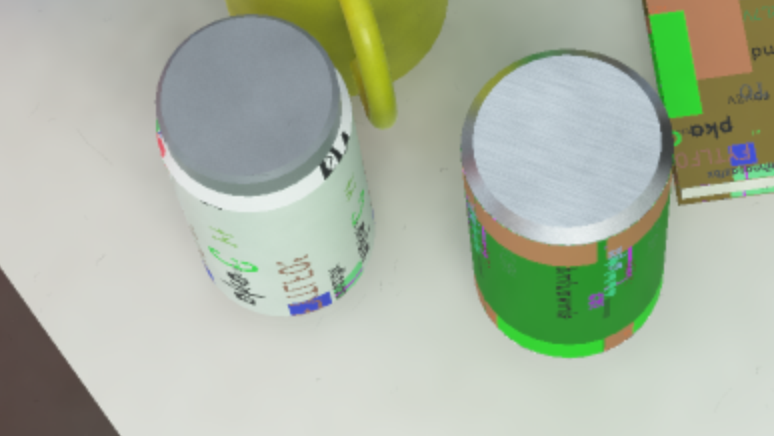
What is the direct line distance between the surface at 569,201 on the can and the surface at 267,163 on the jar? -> Looks like 3.7 inches.
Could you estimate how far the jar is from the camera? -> Somewhere near 31.8 inches.
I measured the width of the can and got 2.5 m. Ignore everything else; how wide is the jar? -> Maybe 2.4 inches.
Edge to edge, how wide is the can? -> That 2.5 m doesn't fit this picture. I'd estimate 2.5 inches.
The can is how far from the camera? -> Maybe 31.4 inches.
